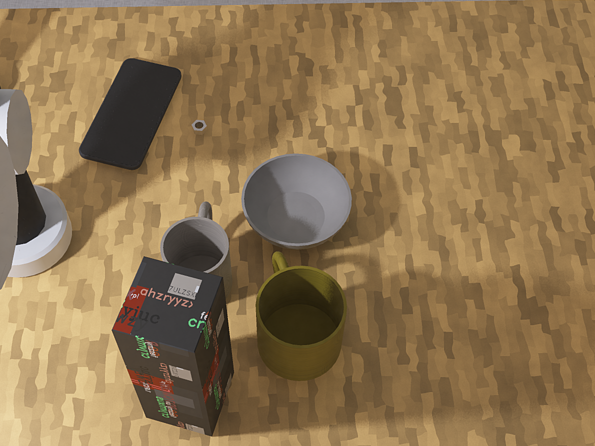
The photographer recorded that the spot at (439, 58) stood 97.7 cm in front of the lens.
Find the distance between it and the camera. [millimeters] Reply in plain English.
The z-distance from the camera to the spot at (439, 58) is 977 mm.

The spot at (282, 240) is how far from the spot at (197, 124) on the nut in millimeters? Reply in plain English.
From the spot at (197, 124) on the nut to the spot at (282, 240) it is 171 mm.

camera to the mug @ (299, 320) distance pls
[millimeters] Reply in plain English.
The depth at the mug @ (299, 320) is 799 mm.

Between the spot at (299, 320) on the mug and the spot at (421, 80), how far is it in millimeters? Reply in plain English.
The vector from the spot at (299, 320) on the mug to the spot at (421, 80) has a length of 327 mm.

